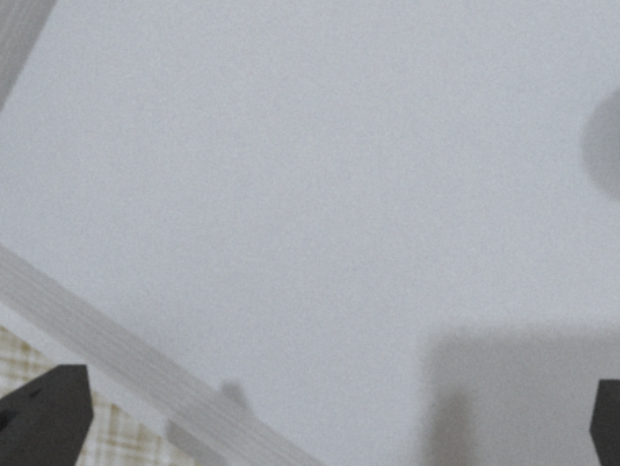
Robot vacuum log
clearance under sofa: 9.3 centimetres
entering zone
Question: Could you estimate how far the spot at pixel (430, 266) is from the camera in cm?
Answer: 15.9 cm

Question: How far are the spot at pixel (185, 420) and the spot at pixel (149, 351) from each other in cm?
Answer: 2.6 cm

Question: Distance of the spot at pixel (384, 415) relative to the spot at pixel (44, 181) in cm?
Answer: 9.5 cm

